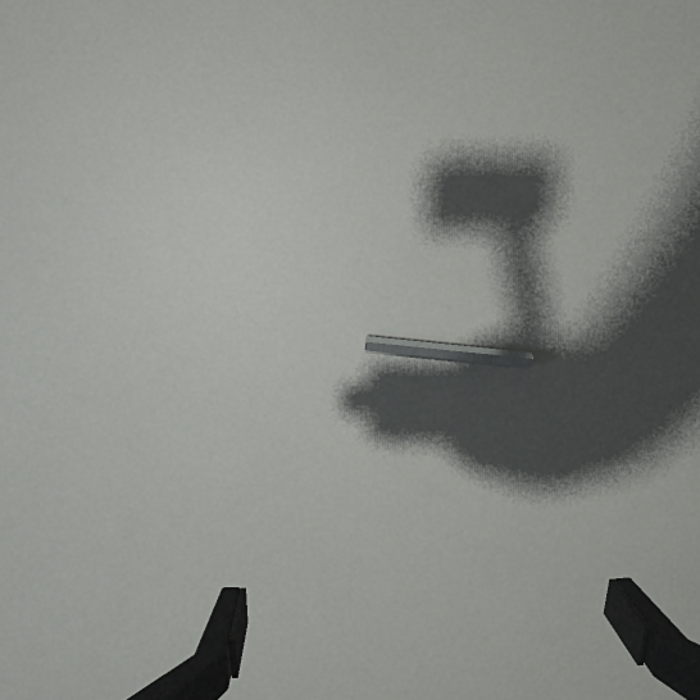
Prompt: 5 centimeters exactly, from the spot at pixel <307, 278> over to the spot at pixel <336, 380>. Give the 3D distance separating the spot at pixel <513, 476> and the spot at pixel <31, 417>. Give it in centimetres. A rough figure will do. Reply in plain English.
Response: Between the spot at pixel <513, 476> and the spot at pixel <31, 417>, the distance is 24 centimeters.

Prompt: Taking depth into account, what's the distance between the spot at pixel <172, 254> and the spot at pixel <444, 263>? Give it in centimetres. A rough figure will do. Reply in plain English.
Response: From the spot at pixel <172, 254> to the spot at pixel <444, 263> it is 12 centimeters.

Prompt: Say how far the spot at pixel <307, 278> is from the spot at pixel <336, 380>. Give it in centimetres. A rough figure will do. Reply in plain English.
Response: The segment joining the spot at pixel <307, 278> and the spot at pixel <336, 380> has a length of 5 centimeters.

